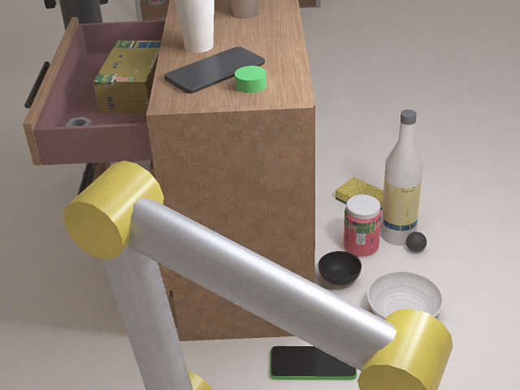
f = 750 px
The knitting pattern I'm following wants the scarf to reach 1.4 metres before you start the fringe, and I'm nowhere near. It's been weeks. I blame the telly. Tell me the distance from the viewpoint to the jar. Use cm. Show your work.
Physical size ≈ 12.7 cm
Endpoints: (360, 256), (363, 195)
Apparent size = √((363 - 360)² + (256 - 195)²) = 61 px
Depth = focal length · physical size / apparent size = 750 · 12.7 / 61 = 156.1 cm
